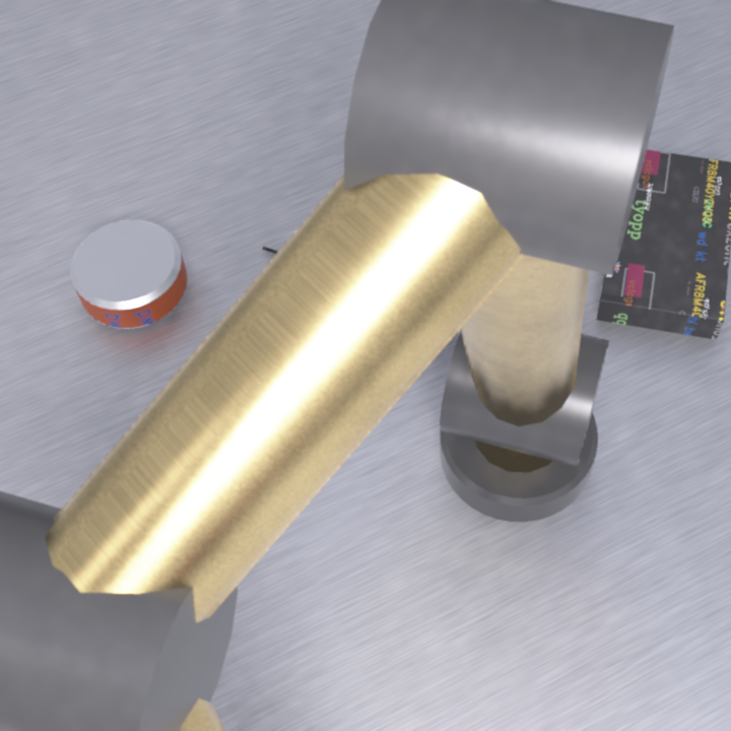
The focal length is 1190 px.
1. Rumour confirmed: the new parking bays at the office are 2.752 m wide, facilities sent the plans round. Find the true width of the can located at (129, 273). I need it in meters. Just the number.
0.083
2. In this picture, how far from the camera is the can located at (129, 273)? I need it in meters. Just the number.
0.906
